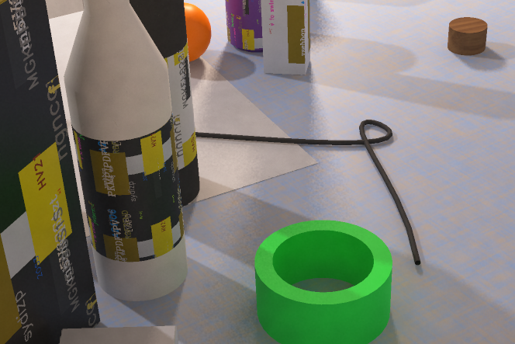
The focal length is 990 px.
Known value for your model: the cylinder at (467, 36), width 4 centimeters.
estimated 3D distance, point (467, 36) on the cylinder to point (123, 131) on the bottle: 52 centimeters
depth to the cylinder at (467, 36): 106 centimeters
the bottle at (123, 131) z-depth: 68 centimeters
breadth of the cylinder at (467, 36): 4 centimeters
